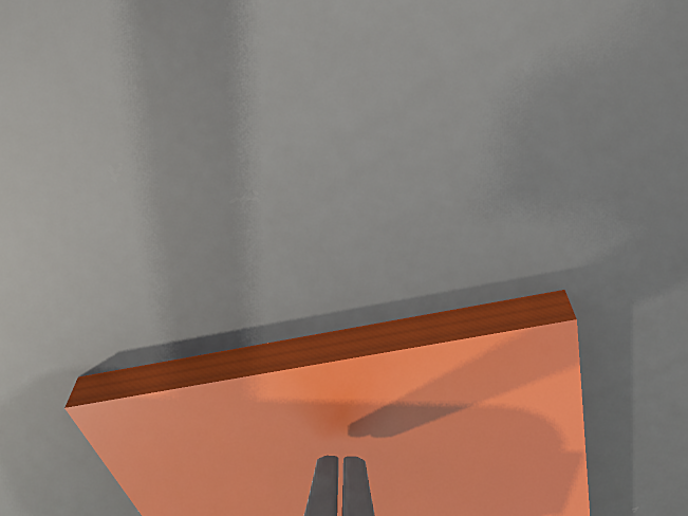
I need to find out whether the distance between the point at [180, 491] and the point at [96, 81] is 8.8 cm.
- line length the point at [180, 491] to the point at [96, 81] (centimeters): 8.5
